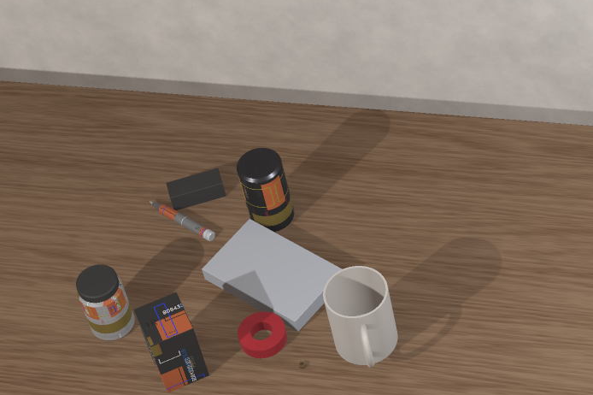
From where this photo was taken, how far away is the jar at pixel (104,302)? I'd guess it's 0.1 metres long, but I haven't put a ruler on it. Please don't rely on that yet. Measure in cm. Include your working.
True size ≈ 11.4 cm
Opposite edges: (90, 267), (119, 337)
Size in the image = √((119 − 90)² + (337 − 267)²) = 76 px
Focal length ≈ 2100 px
Depth = focal length × true size ÷ size in the image = 2100 × 11.4 ÷ 76 = 315.0 cm
